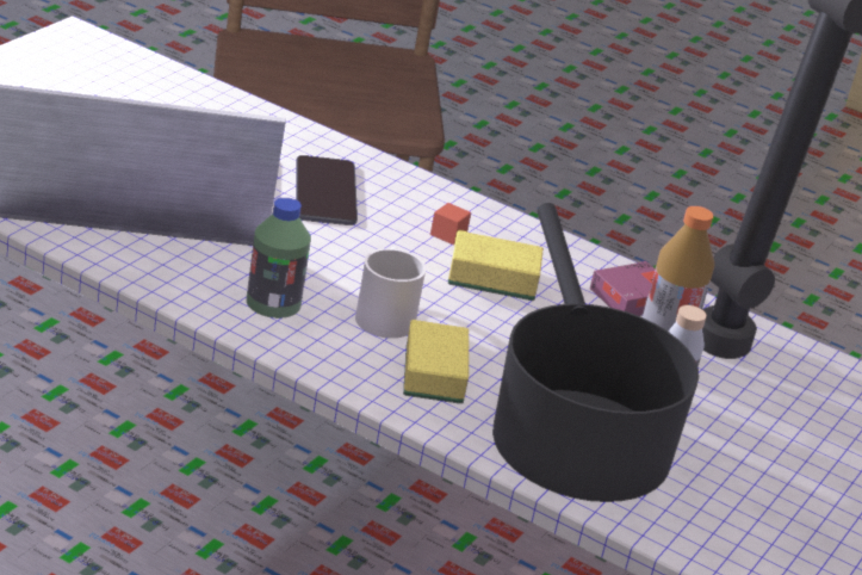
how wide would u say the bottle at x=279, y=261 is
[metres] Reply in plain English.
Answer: Looks like 0.06 meters.
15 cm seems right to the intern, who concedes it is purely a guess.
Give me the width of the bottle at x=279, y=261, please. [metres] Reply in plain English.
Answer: The bottle at x=279, y=261: about 0.06 meters.
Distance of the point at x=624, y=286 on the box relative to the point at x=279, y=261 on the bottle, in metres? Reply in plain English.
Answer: 0.43 meters or so.
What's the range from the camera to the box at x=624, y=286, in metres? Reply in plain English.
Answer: Maybe 2.27 meters.
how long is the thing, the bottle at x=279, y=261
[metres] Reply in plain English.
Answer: My estimate is 0.14 meters.
